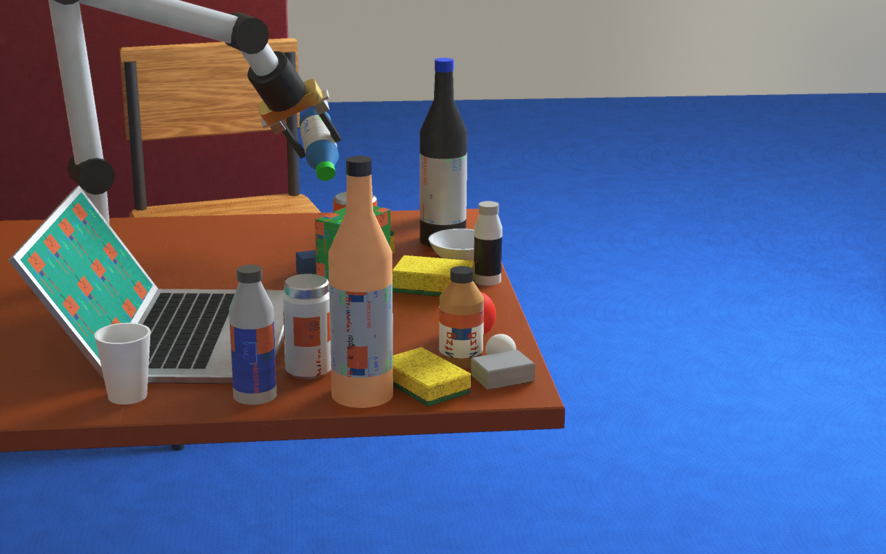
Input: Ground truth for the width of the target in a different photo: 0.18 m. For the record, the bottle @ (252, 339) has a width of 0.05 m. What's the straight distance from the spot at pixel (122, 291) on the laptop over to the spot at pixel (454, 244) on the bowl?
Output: 0.55 m
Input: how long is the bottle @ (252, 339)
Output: 0.17 m
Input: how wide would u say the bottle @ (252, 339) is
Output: 0.05 m
